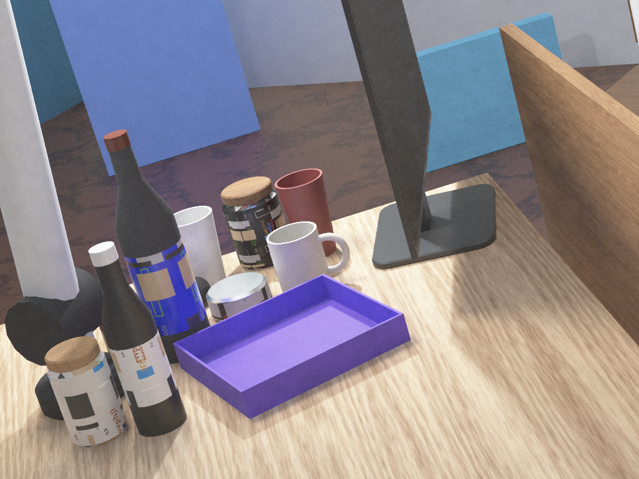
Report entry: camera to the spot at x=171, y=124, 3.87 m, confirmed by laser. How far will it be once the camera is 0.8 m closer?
3.07 m
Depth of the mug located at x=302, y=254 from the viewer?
1.51 m
